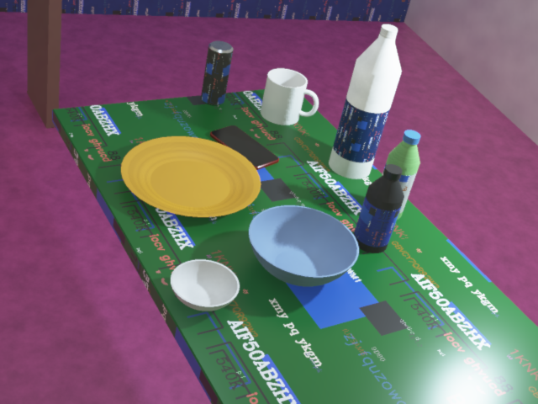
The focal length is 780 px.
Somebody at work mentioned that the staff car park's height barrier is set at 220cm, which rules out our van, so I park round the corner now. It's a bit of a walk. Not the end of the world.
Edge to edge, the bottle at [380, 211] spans 6cm.
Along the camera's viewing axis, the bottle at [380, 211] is 135cm out.
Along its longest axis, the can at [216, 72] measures 14cm.
